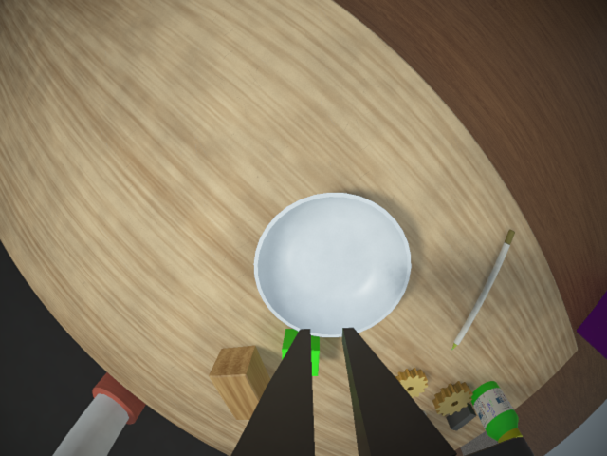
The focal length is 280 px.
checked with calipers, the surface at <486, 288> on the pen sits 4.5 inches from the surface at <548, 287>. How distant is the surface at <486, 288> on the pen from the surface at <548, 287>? 4.5 inches
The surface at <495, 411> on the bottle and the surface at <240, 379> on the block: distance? 12.3 inches
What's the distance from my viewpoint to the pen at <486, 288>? 9.3 inches
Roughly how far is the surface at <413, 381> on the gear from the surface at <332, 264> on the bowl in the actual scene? 6.8 inches
